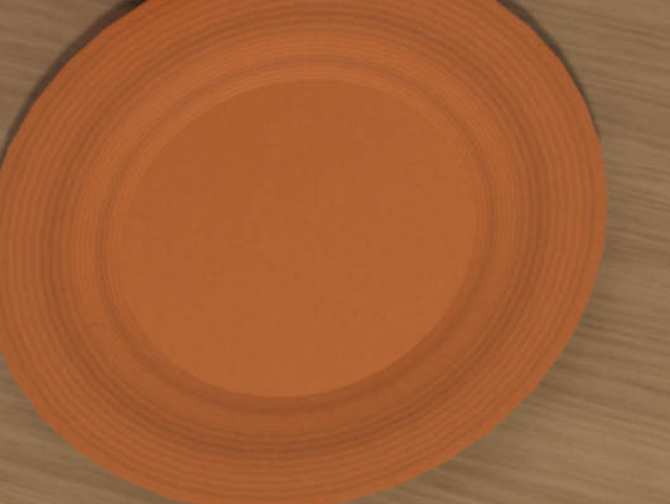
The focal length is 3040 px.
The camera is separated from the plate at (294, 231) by 114 centimetres.
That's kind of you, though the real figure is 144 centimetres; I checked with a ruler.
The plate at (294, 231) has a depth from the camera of 144 centimetres.
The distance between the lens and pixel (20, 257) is 145 centimetres.
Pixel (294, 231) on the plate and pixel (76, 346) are 12 centimetres apart.
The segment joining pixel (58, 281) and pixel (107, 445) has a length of 9 centimetres.
